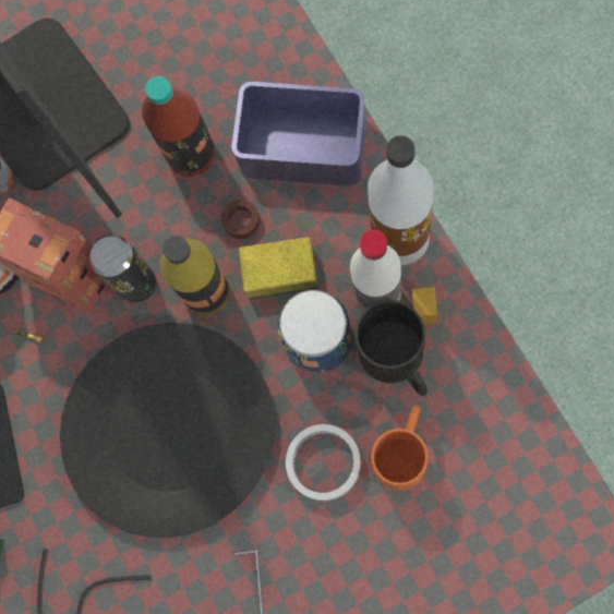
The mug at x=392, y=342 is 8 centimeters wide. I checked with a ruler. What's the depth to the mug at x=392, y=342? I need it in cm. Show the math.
Physical size ~ 8.0 cm, as given
Edges: (358, 349), (423, 347)
Apparent size = sqrt((423 - 358)**2 + (349 - 347)**2) = 65 px
Focal length ~ 1030 px
Depth = focal length * physical size / apparent size = 1030 * 8.0 / 65 = 126.8 cm
